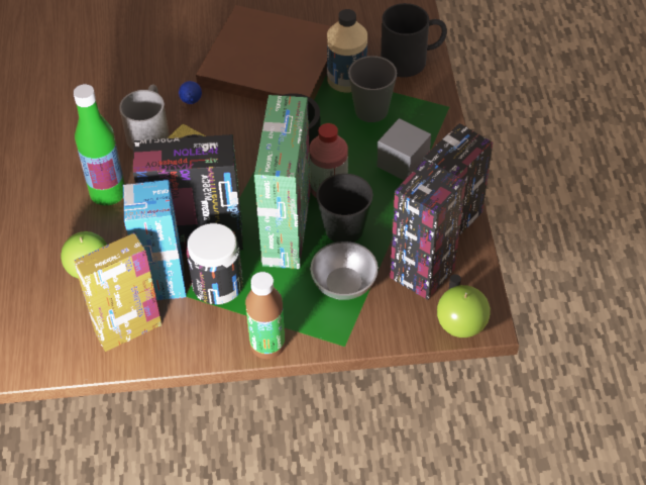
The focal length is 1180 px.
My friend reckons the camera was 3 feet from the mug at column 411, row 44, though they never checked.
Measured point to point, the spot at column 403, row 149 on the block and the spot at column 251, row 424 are 3 feet apart.
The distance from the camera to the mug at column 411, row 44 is 7 feet.
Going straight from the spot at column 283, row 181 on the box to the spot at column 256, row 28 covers 2 feet.
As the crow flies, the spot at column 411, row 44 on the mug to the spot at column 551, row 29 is 4 feet.
